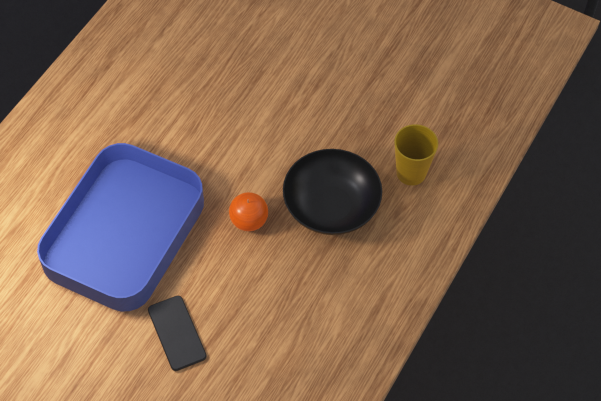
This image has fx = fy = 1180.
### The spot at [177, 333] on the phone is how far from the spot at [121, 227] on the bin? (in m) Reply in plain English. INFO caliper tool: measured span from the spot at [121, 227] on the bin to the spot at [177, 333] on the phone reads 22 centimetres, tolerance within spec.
The spot at [121, 227] on the bin and the spot at [177, 333] on the phone are 0.22 metres apart.

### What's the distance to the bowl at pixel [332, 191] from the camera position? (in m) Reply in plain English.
Measured from the camera, the bowl at pixel [332, 191] is 2 metres away.

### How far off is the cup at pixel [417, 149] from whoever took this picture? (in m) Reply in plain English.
The distance between the lens and the cup at pixel [417, 149] is 2 metres.

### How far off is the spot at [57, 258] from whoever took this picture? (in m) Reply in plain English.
The spot at [57, 258] is at a depth of 1.93 metres.

